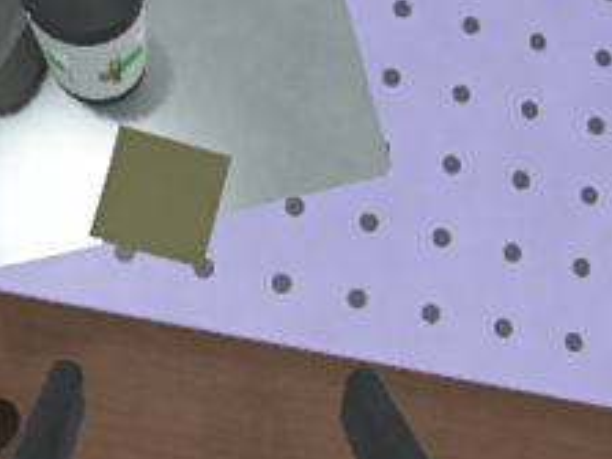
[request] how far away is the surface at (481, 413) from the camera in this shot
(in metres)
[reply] 1.126 m
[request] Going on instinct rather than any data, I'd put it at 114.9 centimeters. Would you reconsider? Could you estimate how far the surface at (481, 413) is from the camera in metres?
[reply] 1.126 m
